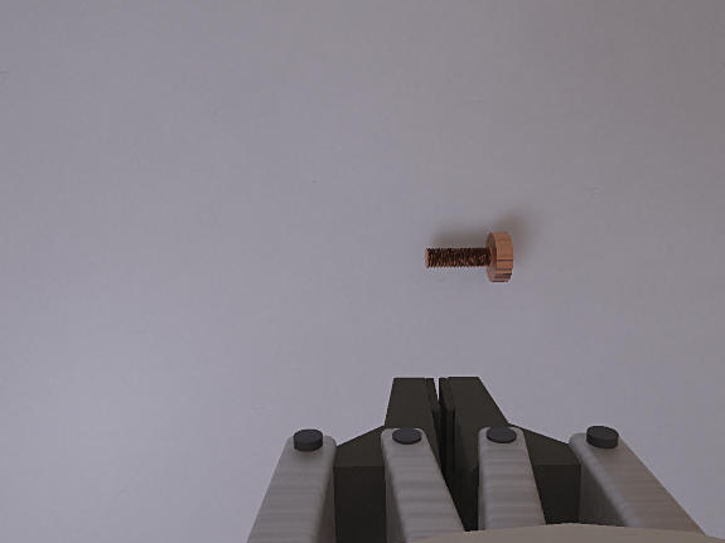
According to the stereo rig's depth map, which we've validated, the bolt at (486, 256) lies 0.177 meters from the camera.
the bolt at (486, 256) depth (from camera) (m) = 0.177
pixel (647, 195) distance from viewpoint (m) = 0.185
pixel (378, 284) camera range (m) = 0.188
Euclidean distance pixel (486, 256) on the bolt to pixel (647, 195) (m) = 0.053
